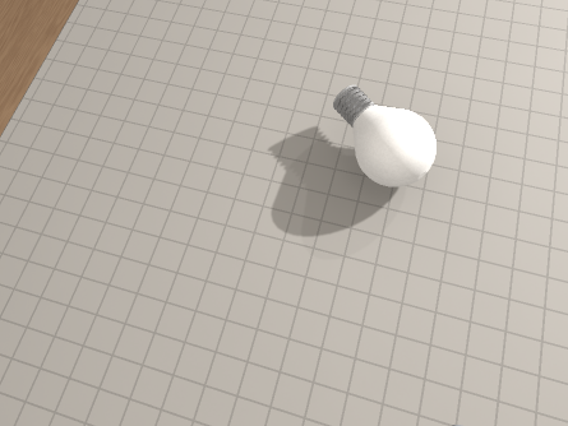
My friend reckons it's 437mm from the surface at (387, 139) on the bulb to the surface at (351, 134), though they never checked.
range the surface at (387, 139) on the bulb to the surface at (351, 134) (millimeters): 38
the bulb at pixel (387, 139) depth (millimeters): 219
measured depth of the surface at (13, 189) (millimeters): 247
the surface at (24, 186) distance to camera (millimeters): 248
